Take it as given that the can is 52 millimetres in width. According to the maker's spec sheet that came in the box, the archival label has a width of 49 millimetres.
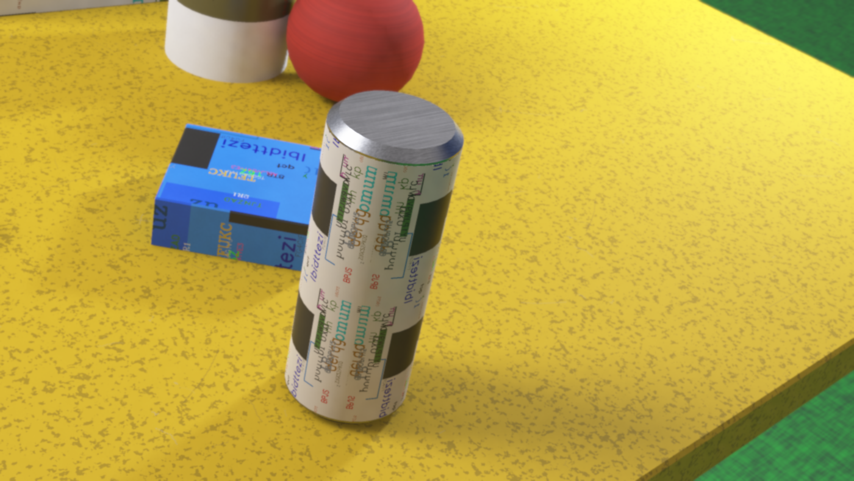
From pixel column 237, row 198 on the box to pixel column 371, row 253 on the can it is 152 millimetres.
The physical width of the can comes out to 52 millimetres.
